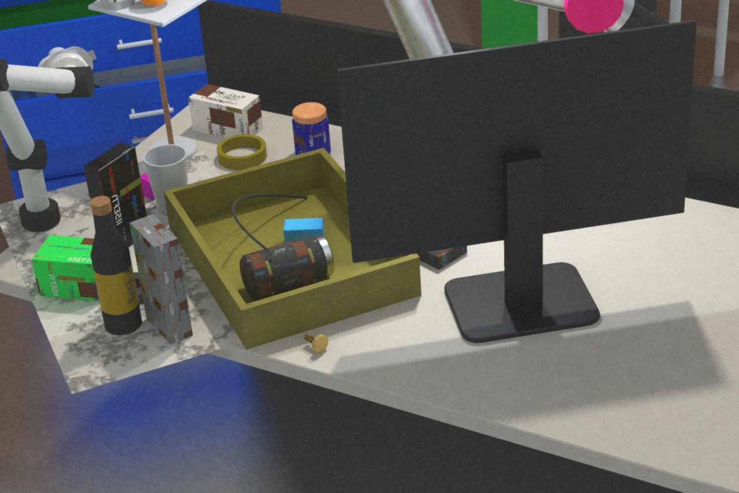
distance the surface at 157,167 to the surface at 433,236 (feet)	1.9
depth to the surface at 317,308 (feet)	7.6
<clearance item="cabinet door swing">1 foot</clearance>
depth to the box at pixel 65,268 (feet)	7.9
